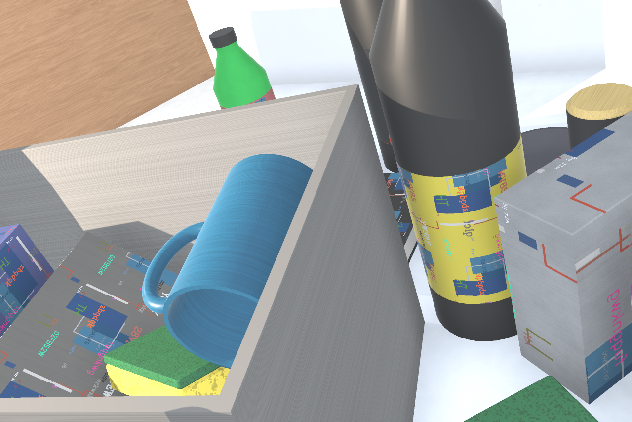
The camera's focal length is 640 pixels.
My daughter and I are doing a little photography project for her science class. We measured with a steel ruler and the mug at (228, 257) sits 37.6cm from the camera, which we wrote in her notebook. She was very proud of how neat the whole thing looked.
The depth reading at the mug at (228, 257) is 37.6cm.
